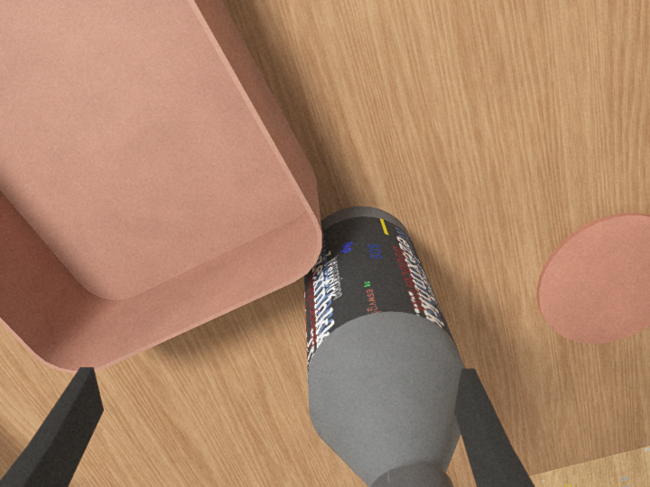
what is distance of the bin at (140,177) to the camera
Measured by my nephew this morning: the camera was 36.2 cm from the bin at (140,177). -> 36.2 cm
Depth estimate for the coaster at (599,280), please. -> 41.7 cm
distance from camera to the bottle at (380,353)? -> 24.6 cm
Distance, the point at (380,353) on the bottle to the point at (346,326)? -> 2.7 cm
